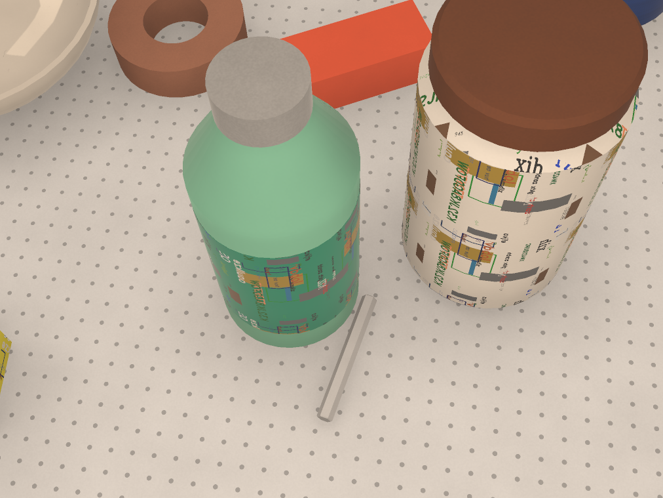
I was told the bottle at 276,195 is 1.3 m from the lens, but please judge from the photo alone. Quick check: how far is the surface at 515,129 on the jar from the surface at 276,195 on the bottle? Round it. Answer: Roughly 0.07 m in a straight line.
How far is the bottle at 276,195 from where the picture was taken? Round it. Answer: Maybe 0.25 m.
